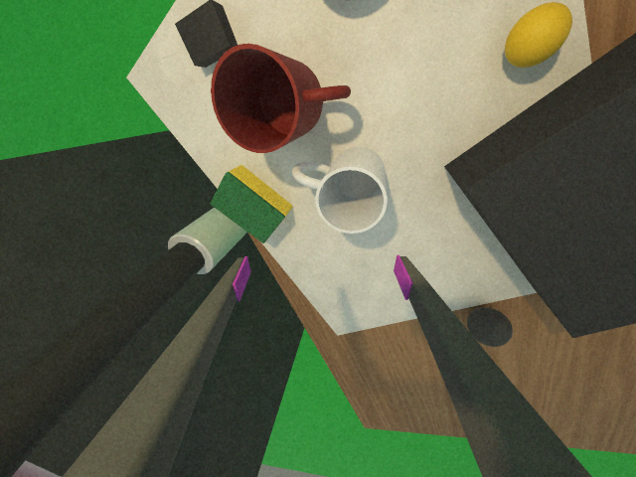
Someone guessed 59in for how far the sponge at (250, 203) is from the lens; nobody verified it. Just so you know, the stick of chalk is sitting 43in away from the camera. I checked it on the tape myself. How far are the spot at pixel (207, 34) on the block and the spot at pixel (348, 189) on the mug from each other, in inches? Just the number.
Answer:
8.7
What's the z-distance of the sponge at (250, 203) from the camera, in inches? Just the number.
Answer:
12.1
